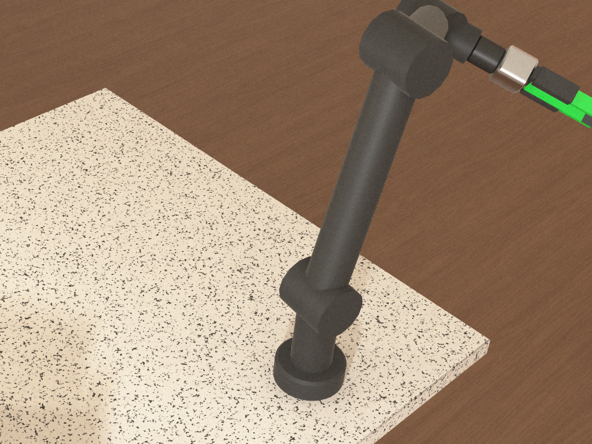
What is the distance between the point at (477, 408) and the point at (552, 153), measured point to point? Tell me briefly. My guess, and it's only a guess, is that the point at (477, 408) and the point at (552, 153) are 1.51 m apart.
Roughly 1.2 m in a straight line.
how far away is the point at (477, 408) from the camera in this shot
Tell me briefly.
2.85 m from the camera.
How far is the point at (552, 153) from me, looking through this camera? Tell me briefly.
Close to 3.77 m.
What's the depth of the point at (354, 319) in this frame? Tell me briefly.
1.5 m or so.
